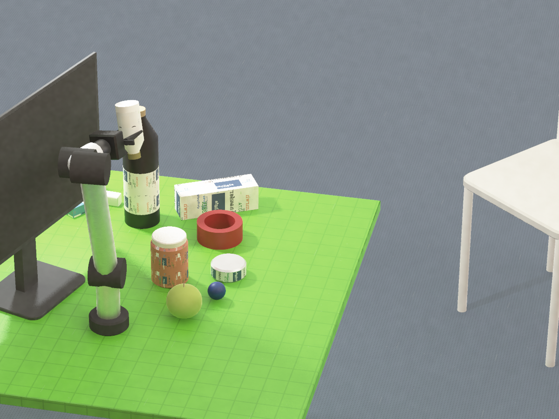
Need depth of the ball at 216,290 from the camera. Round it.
17 feet

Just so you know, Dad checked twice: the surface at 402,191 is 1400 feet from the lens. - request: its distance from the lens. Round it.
That 1400 feet doesn't fit this picture. I'd estimate 24 feet.

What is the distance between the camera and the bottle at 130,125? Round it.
17 feet

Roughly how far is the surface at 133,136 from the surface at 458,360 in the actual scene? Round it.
6 feet

